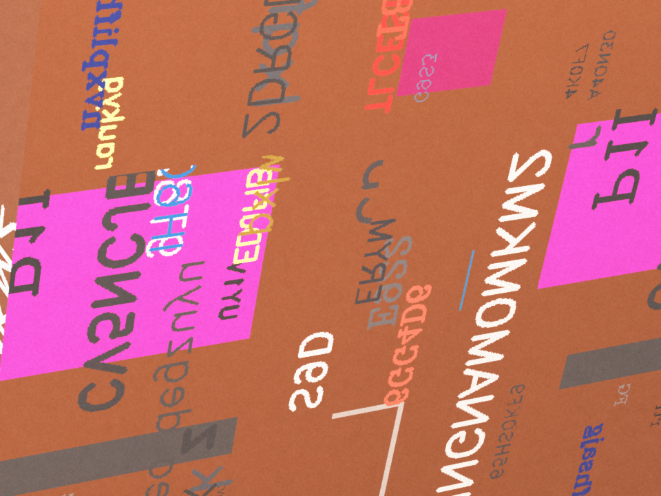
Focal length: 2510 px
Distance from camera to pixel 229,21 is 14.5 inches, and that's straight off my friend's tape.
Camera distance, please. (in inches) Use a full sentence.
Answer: The distance between the lens and pixel 229,21 is 14.5 inches.
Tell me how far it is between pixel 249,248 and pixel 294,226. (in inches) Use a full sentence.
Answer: The Euclidean distance from pixel 249,248 to pixel 294,226 measures 0.3 inches.
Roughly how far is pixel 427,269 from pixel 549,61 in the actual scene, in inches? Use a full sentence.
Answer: The Euclidean distance from pixel 427,269 to pixel 549,61 measures 1.6 inches.
